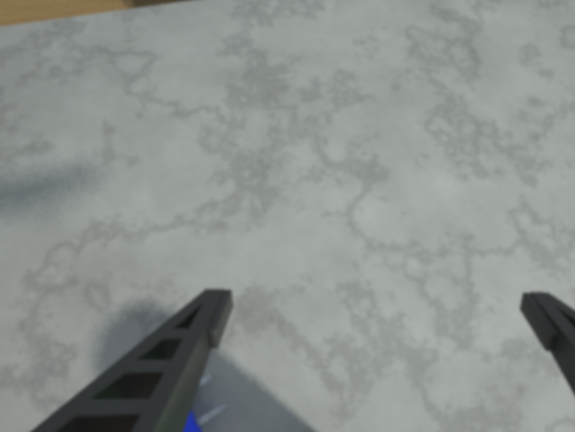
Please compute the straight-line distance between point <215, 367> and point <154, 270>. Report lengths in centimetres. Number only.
7.7

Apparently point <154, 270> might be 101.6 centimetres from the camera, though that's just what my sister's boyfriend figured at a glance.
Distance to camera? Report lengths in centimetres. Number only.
32.5

